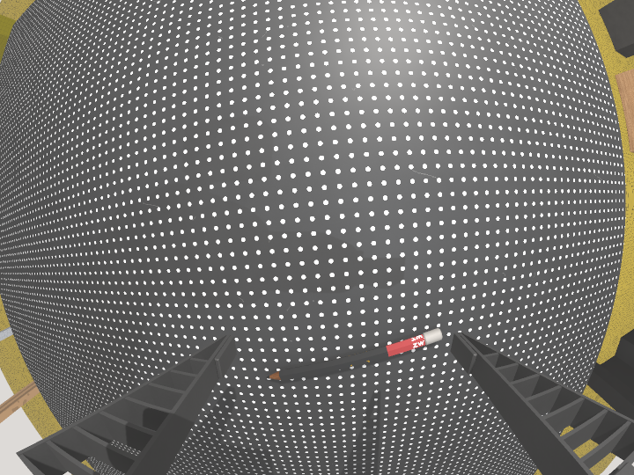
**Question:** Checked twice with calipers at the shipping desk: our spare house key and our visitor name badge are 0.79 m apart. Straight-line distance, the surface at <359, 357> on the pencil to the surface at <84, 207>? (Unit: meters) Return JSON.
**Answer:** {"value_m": 0.295}

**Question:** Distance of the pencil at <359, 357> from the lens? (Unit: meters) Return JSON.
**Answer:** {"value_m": 0.19}

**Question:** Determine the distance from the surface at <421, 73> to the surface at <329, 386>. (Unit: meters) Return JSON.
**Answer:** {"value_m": 0.264}

